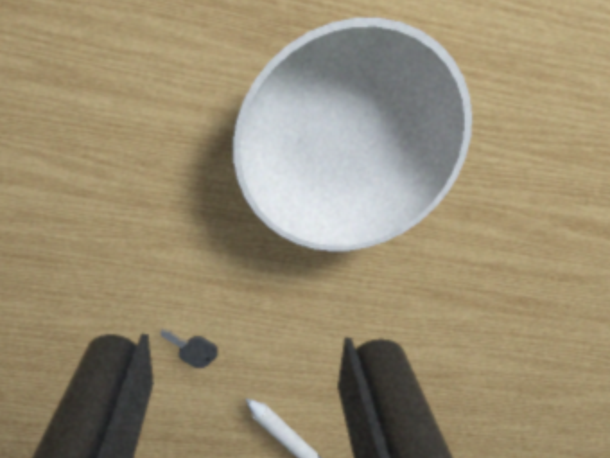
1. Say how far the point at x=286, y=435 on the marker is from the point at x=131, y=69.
10.4 inches
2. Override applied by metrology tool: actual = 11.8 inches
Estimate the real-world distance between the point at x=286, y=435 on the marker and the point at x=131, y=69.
11.8 inches
